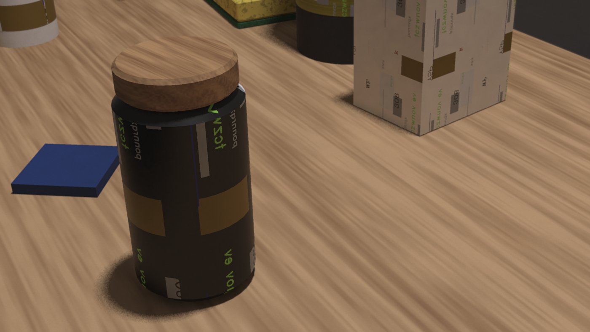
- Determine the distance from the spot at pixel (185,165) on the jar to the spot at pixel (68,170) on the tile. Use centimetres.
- about 17.4 cm
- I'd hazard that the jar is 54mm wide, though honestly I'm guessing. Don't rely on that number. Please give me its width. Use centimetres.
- about 5.9 cm
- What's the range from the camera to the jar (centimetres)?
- about 36.4 cm
